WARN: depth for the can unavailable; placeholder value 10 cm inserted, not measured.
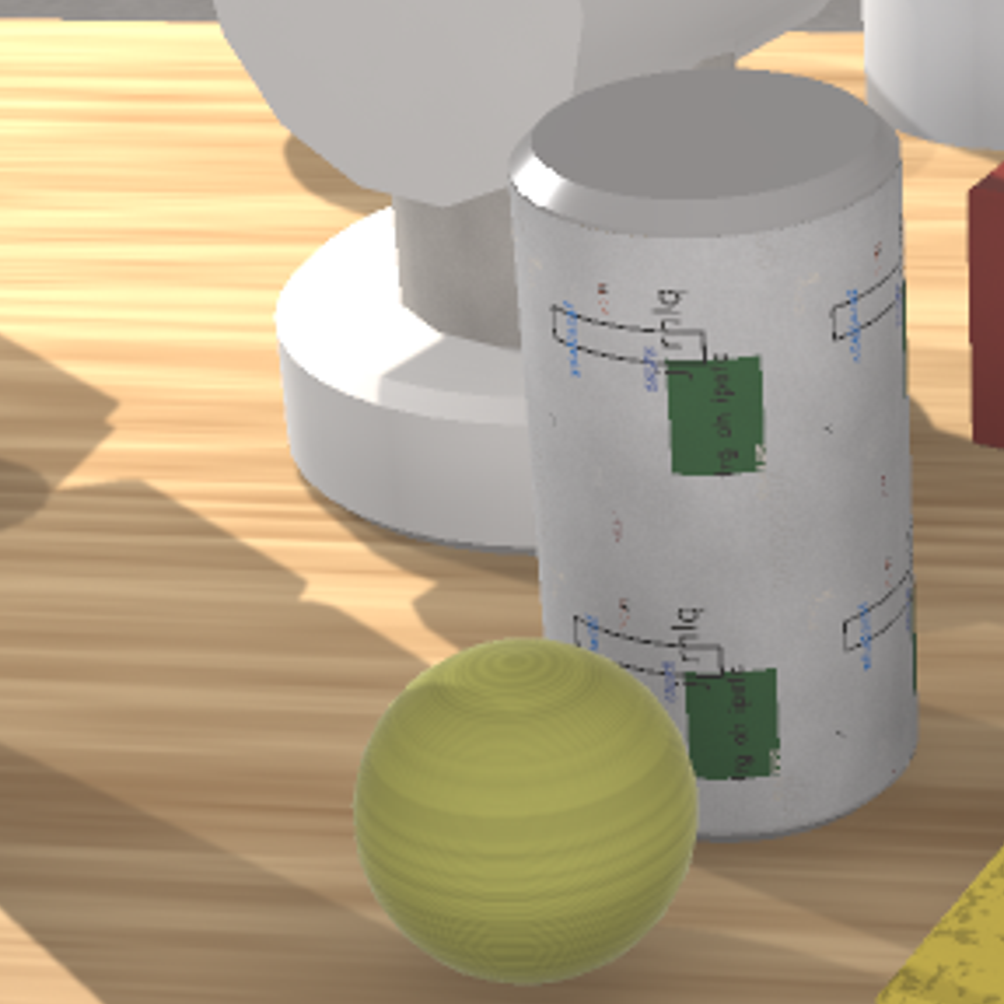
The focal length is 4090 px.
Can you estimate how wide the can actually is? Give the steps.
Distance from the camera ≈ 69.5 cm
Edges: (532, 462), (906, 449)
Apparent size = √((906 − 532)² + (462 − 449)²) = 374 px
Real size = distance from the camera × apparent size / focal length = 69.5 × 374 / 4090 = 6.4 cm
